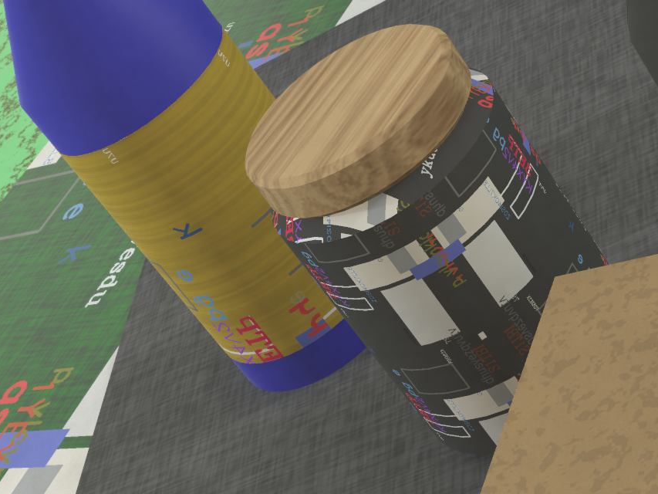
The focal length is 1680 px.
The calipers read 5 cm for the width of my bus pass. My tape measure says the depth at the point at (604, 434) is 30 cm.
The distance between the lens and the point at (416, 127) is 34 cm.
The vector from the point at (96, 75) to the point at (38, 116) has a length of 2 cm.
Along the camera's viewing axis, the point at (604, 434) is 30 cm out.
